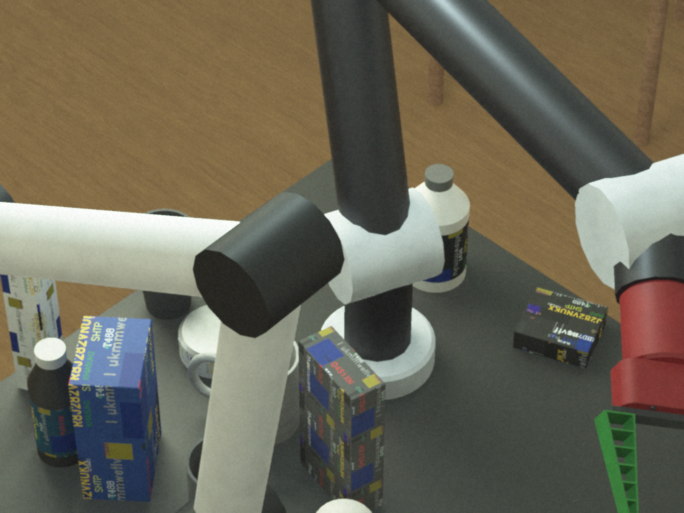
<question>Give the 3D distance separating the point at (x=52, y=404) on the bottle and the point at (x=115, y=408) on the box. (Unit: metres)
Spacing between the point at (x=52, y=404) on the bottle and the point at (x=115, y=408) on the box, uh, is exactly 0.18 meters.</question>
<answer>0.18 meters</answer>
